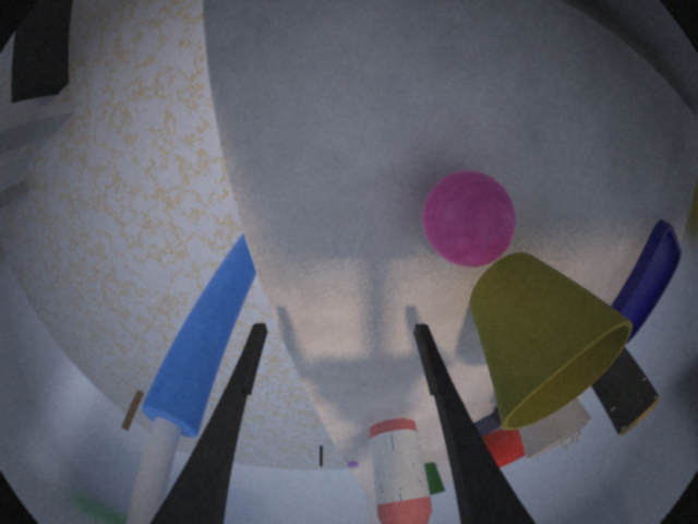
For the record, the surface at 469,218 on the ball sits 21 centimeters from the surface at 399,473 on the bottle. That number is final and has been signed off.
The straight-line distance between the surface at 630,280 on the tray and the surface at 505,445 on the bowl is 26.6 centimeters.
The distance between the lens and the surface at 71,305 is 109.8 centimeters.
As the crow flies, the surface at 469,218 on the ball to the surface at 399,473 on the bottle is 21 centimeters.
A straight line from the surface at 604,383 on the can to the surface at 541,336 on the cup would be 14.4 centimeters long.
